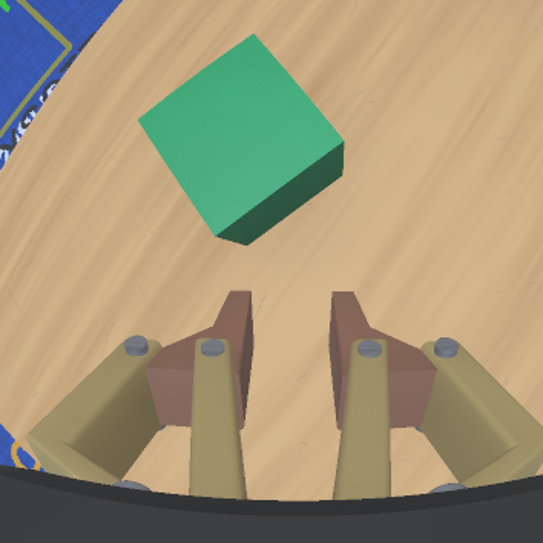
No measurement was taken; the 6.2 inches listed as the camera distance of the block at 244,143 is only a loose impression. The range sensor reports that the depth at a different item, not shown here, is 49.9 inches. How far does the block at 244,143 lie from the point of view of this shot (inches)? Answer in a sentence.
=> The scene depth at the block at 244,143 is 4.7 inches.
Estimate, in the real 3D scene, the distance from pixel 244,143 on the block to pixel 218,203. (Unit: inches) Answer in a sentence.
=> The segment joining pixel 244,143 on the block and pixel 218,203 has a length of 0.7 inches.
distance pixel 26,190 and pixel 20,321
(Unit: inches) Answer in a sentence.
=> Measured point to point, pixel 26,190 and pixel 20,321 are 2.3 inches apart.
